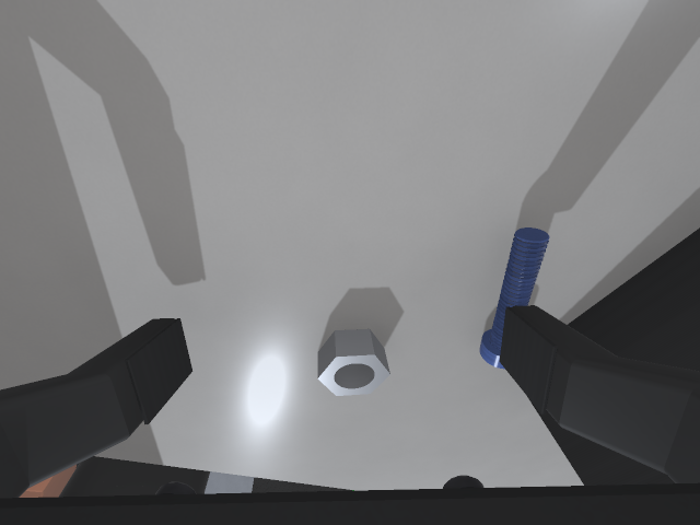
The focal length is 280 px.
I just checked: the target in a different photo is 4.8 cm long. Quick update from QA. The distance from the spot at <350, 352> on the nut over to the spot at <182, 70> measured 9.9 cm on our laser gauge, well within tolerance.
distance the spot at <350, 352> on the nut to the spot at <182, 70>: 9.9 cm.
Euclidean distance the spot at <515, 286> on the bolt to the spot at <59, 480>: 214.2 cm.
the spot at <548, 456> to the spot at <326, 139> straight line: 27.1 cm.
